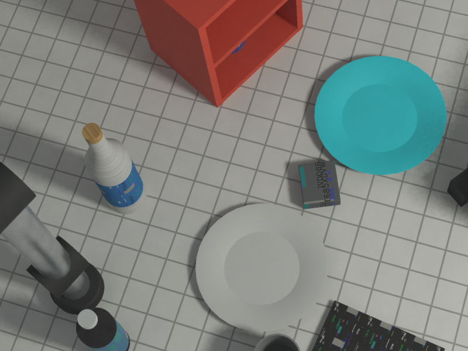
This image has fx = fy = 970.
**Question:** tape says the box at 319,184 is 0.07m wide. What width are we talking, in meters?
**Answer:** 0.07m

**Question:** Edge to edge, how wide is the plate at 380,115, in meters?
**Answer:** 0.26m

